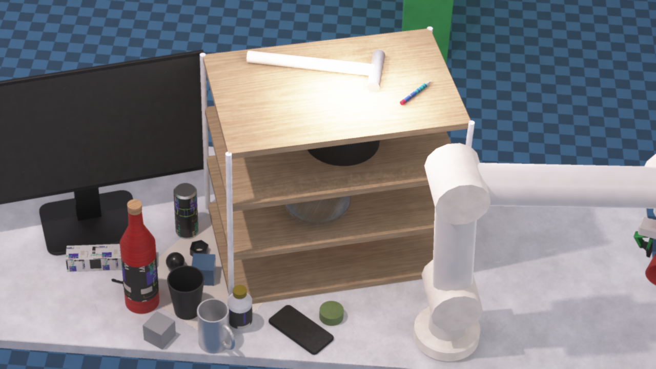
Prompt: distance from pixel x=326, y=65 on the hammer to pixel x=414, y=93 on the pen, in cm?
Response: 20 cm

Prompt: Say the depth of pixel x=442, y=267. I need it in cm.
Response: 307 cm

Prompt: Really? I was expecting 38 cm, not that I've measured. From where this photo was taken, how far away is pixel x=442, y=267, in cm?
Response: 307 cm

